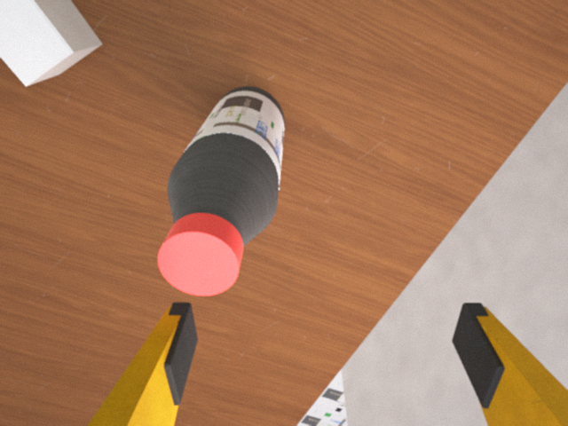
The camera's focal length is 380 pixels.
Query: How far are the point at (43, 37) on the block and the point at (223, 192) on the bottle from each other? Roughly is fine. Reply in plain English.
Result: My estimate is 7 inches.
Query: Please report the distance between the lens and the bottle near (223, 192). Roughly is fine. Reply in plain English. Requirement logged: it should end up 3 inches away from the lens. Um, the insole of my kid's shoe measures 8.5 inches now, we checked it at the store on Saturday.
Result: Looks like 6 inches.
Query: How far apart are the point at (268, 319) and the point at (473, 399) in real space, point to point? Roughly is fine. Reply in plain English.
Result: Looks like 18 inches.
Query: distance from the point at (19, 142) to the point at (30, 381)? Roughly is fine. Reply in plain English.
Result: Straight line: 13 inches.
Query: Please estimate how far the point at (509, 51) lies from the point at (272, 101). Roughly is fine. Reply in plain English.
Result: It's about 7 inches.
